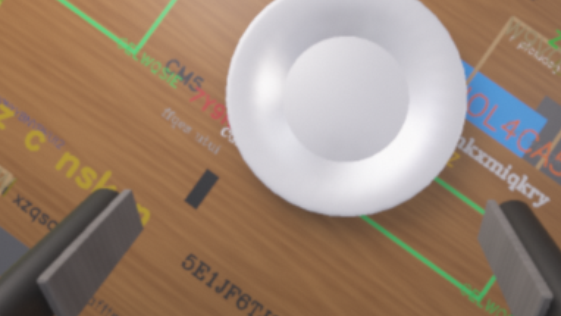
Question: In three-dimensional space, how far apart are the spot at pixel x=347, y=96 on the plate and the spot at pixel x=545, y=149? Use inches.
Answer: 5.5 inches

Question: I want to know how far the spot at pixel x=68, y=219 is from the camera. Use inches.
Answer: 4.3 inches

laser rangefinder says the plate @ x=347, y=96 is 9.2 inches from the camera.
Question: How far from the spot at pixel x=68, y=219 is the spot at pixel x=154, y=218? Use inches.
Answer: 6.1 inches

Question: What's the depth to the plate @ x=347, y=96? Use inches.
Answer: 9.2 inches

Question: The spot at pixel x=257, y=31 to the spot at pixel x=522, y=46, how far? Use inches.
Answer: 7 inches

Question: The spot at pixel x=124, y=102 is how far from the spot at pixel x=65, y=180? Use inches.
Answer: 2.6 inches

